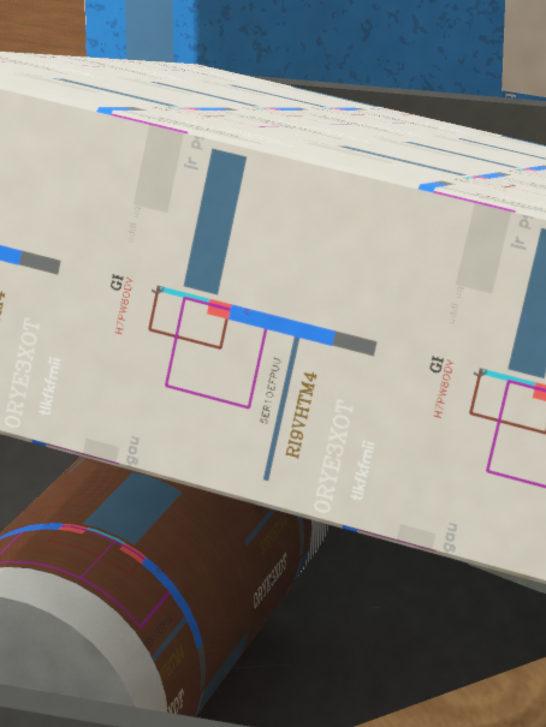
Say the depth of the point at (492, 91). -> ~101.4 cm.
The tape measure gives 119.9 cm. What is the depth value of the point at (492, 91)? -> 119.9 cm.
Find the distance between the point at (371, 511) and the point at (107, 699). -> ~18.8 cm.
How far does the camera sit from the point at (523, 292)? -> ~42 cm.
